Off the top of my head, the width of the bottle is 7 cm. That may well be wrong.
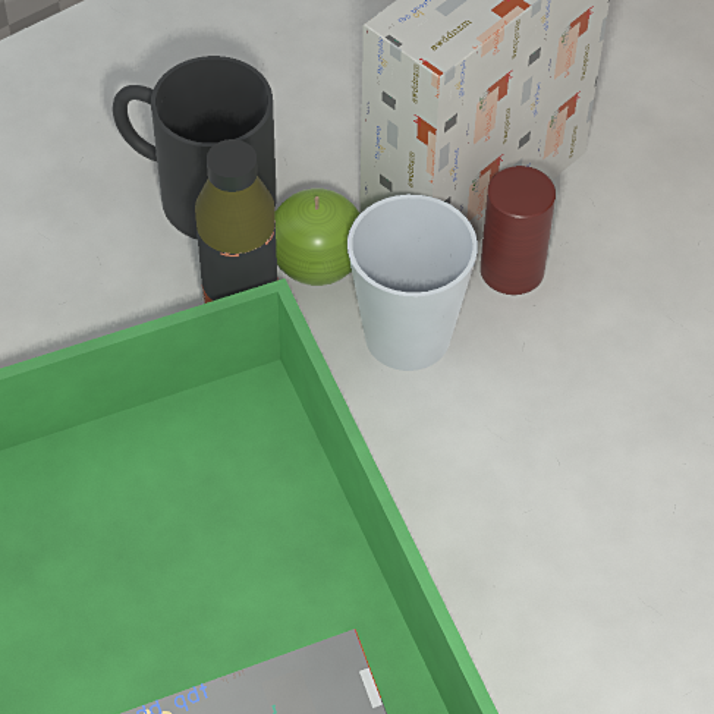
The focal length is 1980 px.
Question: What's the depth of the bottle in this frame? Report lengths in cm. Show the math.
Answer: Physical size ~ 4.7 cm
Endpoints: (197, 223), (275, 216)
Apparent size = sqrt((275 - 197)**2 + (223 - 216)**2) = 78 px
Depth = focal length * physical size / apparent size = 1980 * 4.7 / 78 = 119.3 cm
